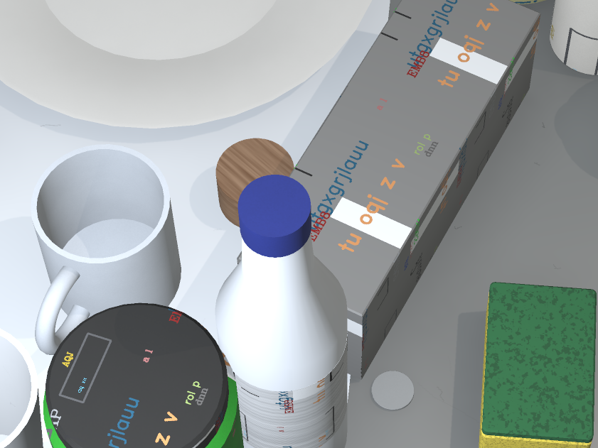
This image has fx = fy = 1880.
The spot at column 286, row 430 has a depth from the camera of 89.3cm.
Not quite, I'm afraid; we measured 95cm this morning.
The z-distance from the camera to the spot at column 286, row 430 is 95cm.
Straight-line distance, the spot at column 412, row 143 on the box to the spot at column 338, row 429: 16.4cm.
